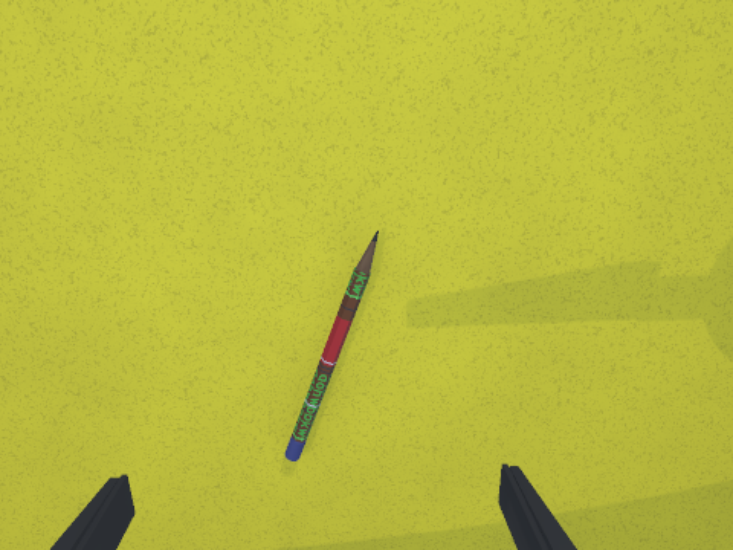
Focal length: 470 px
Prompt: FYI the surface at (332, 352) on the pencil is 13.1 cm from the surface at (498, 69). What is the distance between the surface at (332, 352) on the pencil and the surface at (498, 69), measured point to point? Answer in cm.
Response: 13.1

